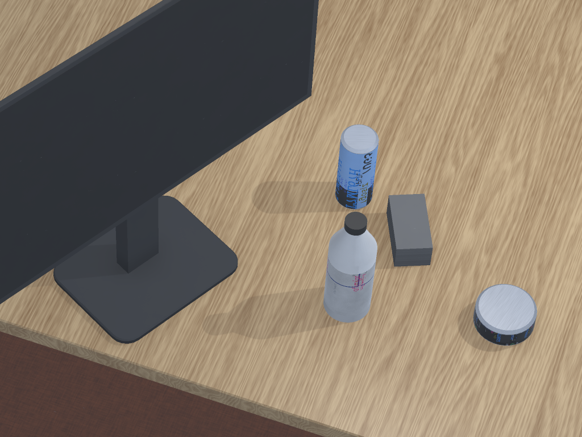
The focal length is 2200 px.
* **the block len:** 0.1 meters.
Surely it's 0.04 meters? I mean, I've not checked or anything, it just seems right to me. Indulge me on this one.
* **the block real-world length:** 0.1 meters.
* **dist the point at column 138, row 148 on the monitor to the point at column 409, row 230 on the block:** 0.45 meters.
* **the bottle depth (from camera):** 2.94 meters.
